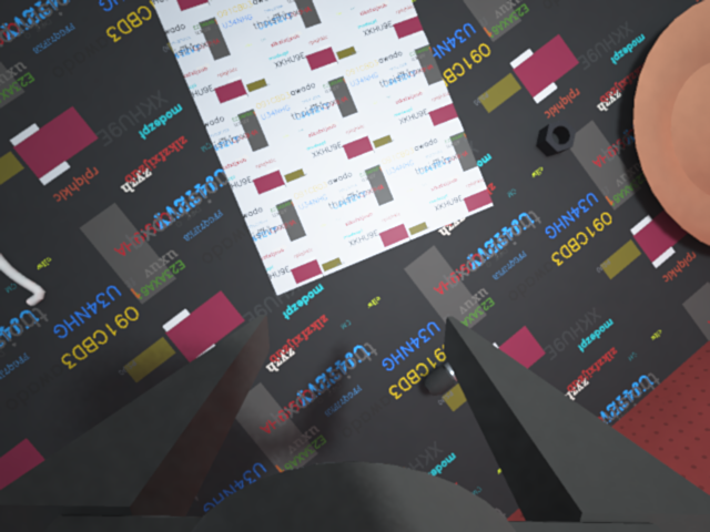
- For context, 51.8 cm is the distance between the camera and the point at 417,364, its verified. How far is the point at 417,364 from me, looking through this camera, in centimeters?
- 51.8 cm
